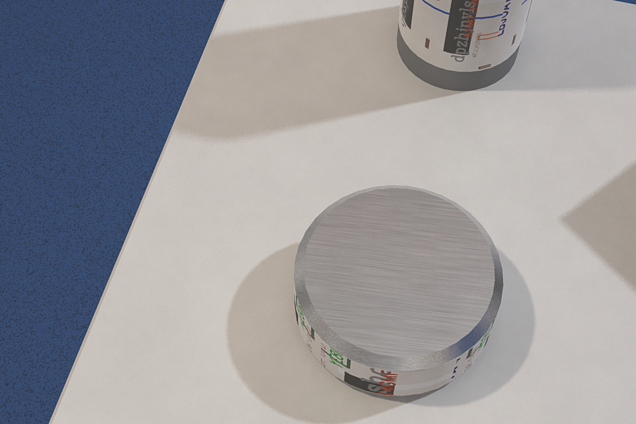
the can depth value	39.9 cm
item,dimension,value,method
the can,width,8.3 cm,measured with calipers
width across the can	8.3 cm
